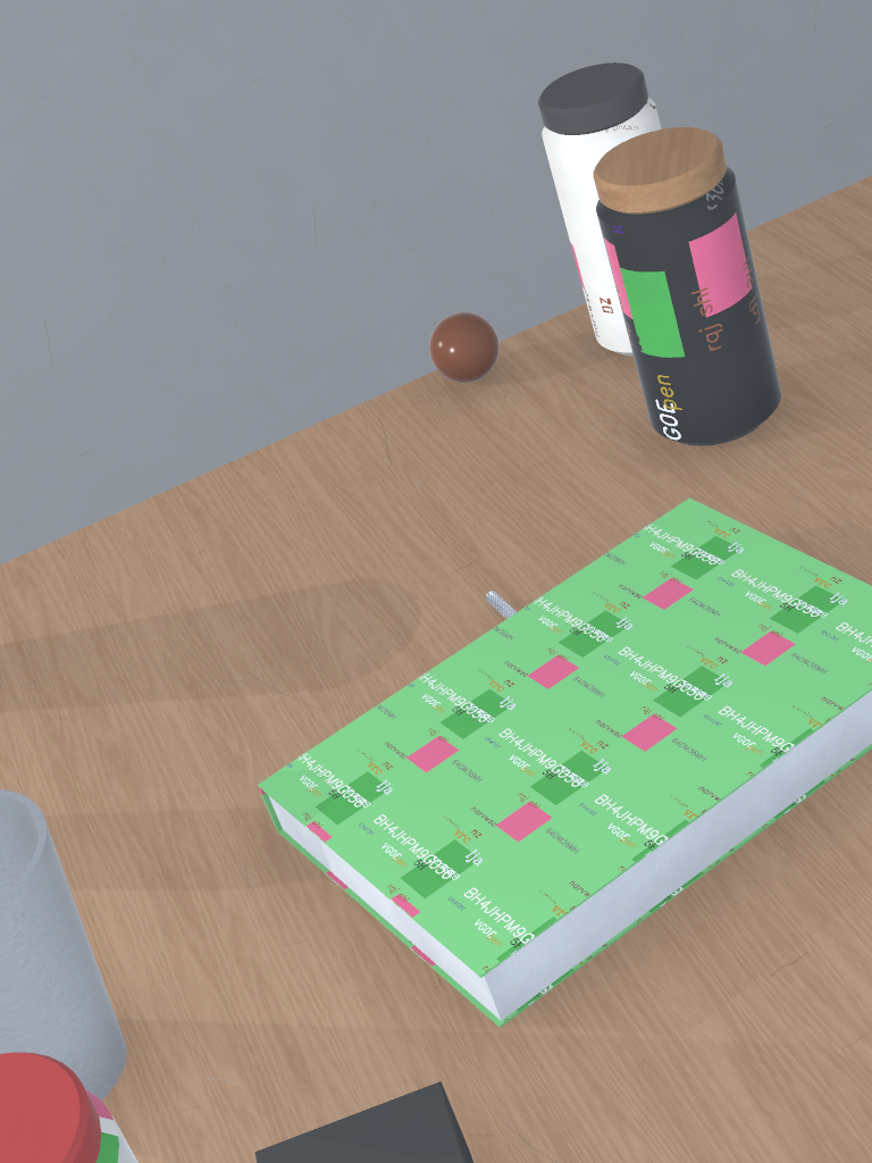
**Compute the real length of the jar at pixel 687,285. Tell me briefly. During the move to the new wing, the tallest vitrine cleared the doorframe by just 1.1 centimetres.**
close to 15.8 centimetres

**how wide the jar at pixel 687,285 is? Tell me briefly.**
The jar at pixel 687,285: about 6.7 centimetres.

